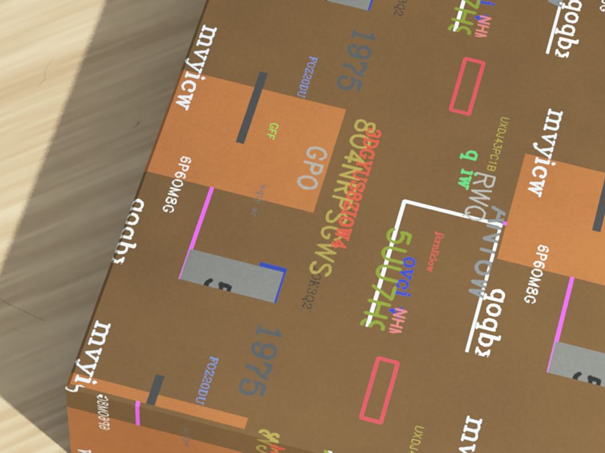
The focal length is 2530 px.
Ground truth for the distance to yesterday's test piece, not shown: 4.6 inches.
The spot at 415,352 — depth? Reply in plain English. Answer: The spot at 415,352 has a depth from the camera of 21.7 inches.
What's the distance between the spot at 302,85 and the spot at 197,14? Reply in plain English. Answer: A straight line from the spot at 302,85 to the spot at 197,14 would be 2.4 inches long.
